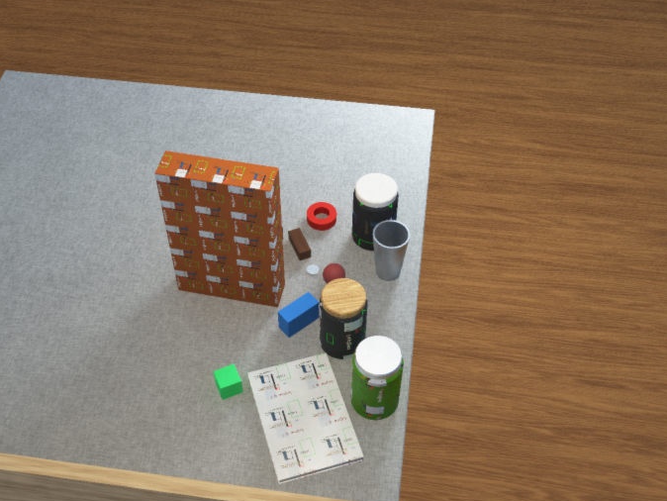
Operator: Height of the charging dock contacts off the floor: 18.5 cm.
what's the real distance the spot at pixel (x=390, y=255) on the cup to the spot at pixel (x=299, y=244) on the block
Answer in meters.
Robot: 0.2
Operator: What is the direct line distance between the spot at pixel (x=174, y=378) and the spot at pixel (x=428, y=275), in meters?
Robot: 1.4
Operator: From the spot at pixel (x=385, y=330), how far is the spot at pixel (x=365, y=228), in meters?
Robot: 0.2
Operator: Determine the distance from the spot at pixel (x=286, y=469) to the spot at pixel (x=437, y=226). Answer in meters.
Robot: 1.64
